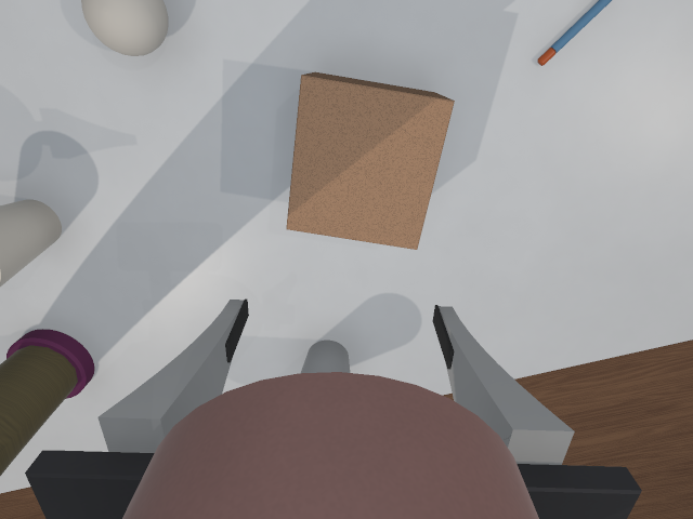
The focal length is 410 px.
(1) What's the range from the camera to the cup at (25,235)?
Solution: 14.4 inches
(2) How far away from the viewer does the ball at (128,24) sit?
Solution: 11.3 inches
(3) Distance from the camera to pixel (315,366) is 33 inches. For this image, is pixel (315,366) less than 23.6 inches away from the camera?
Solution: nope
